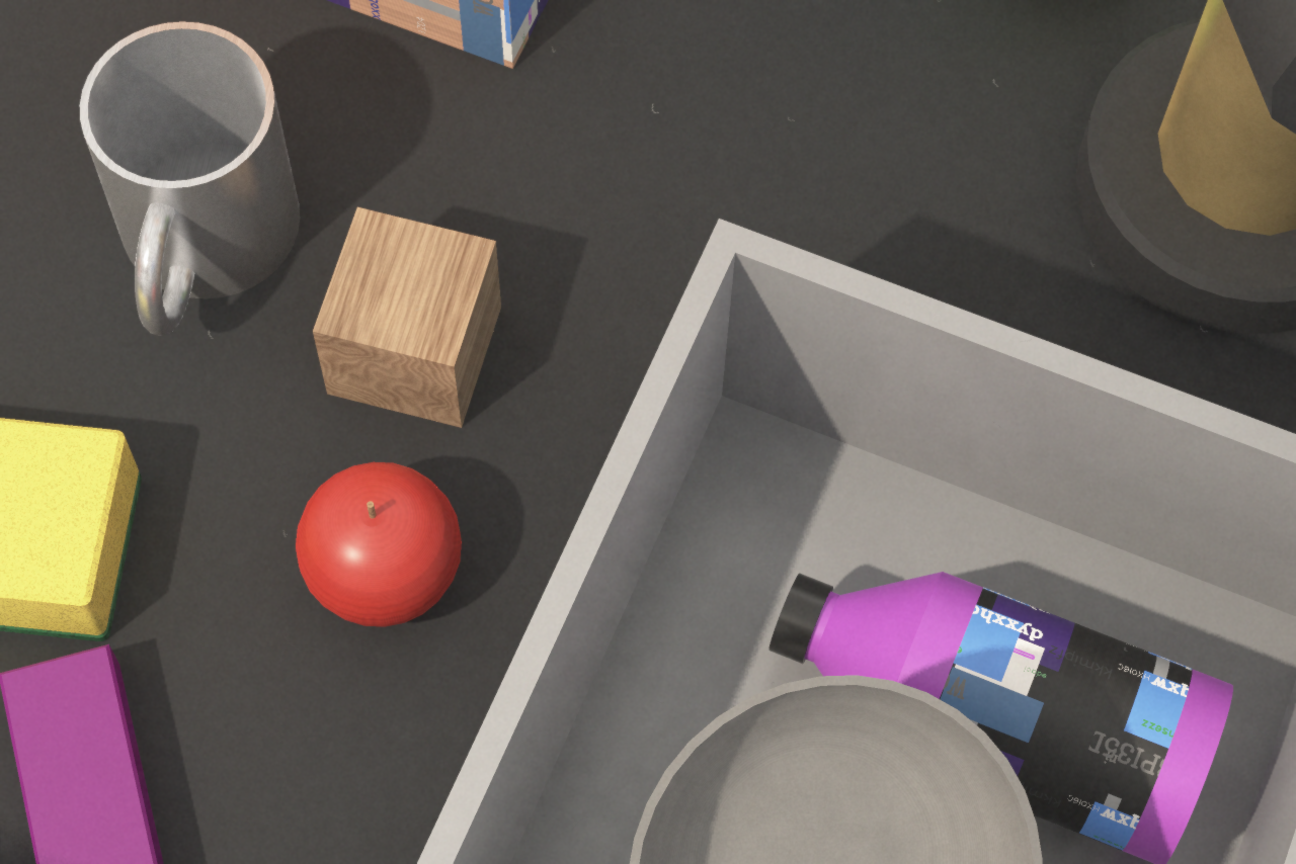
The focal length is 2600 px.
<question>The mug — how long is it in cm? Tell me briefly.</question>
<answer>Probably 11 cm.</answer>
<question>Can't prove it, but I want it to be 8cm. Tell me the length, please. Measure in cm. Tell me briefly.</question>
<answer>Around 11 cm long.</answer>
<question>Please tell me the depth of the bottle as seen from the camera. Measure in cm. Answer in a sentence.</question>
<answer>It's roughly 88.6 cm from the lens.</answer>
